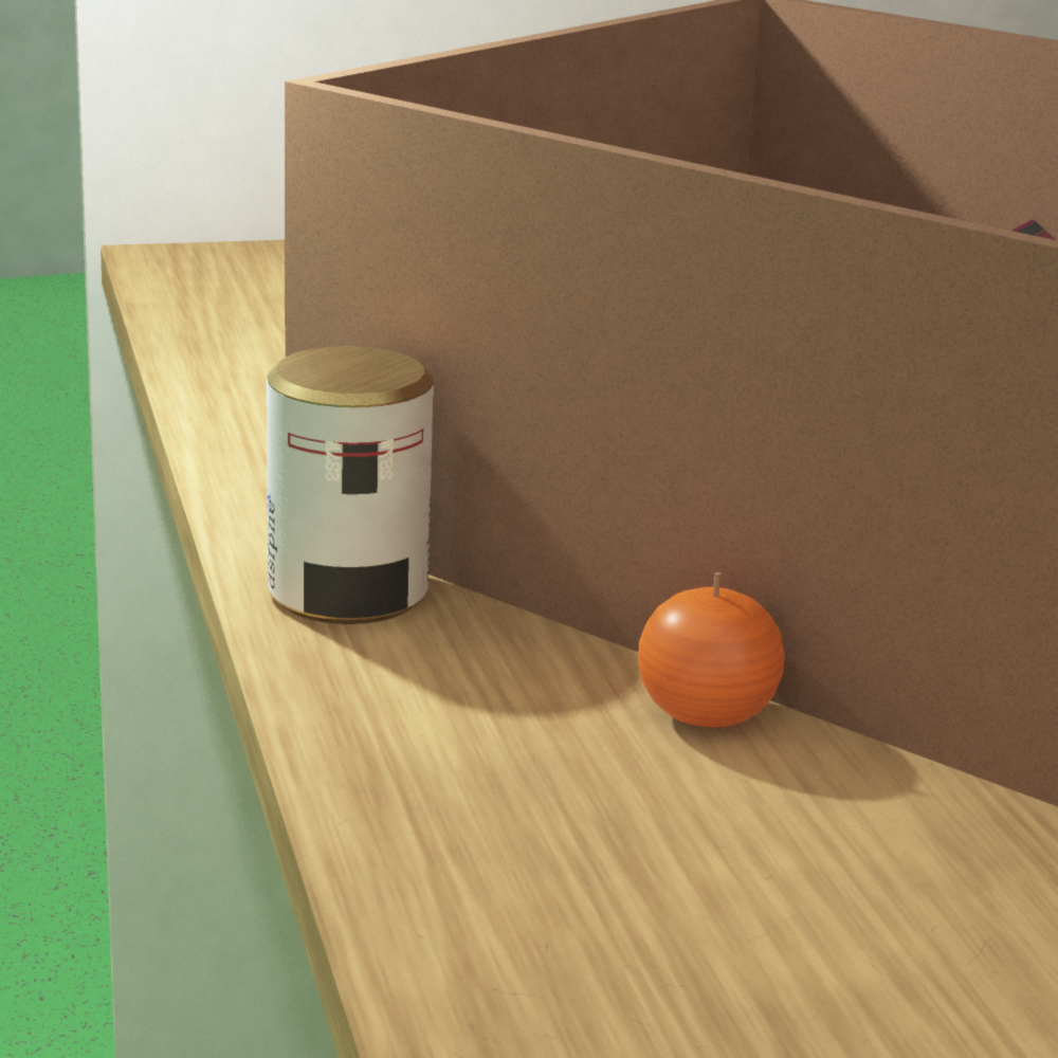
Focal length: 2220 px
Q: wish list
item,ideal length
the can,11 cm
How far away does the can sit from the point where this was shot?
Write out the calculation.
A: True size ≈ 12.6 cm
Edge pixels: (350, 346), (350, 623)
Apparent size = 623 - 346 = 277 px
Distance from the camera = focal length · true size / apparent size = 2220 · 12.6 / 277 = 101.0 cm
